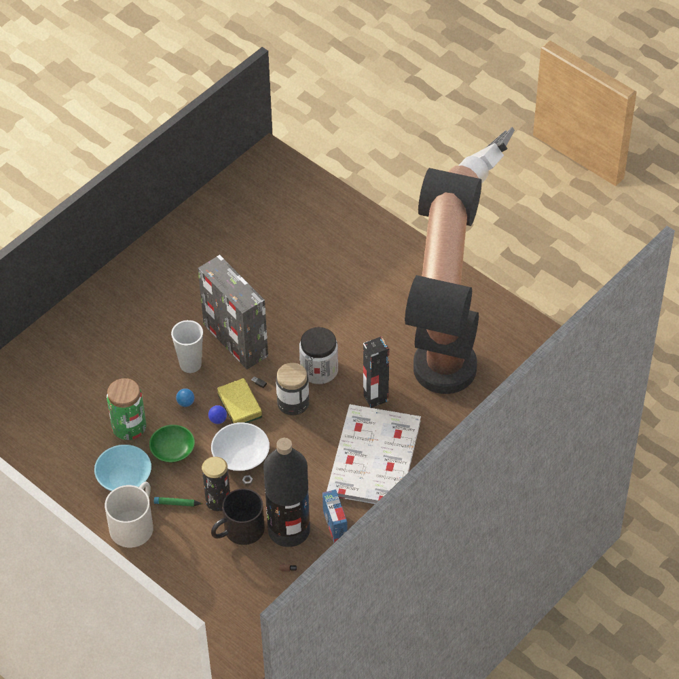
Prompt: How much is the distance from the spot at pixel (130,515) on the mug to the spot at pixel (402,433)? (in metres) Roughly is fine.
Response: About 0.6 meters

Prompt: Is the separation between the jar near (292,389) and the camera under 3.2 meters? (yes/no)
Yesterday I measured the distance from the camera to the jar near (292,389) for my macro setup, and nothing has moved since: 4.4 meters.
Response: No

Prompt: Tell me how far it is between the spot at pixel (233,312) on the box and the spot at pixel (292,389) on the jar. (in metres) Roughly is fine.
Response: About 0.2 meters

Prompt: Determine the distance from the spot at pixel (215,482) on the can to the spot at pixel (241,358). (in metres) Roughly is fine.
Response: About 0.4 meters

